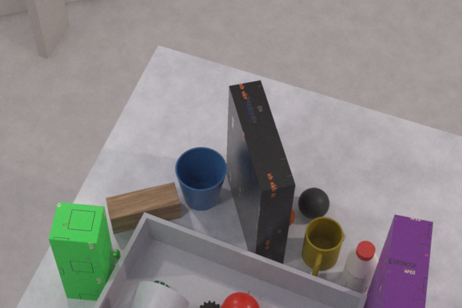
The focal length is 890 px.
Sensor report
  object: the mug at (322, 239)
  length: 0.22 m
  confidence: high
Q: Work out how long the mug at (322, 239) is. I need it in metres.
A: 0.22 m
